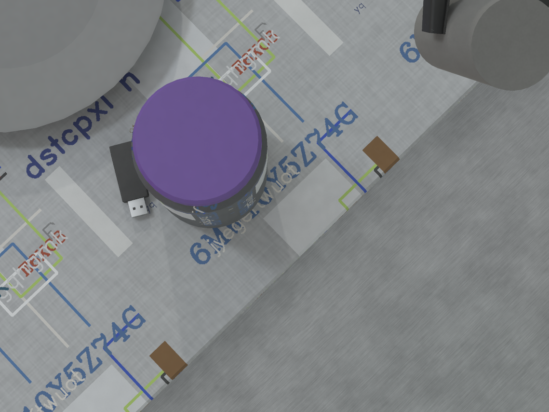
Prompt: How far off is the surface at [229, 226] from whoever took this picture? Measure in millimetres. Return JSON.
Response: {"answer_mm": 665}

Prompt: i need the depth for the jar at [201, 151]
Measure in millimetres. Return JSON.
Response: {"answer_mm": 534}

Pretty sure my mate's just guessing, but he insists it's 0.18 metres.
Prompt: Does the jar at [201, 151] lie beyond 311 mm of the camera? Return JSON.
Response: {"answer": true}

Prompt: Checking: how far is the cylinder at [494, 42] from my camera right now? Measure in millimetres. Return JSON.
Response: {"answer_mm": 311}

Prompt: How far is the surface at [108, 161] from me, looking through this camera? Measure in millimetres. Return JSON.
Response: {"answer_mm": 669}

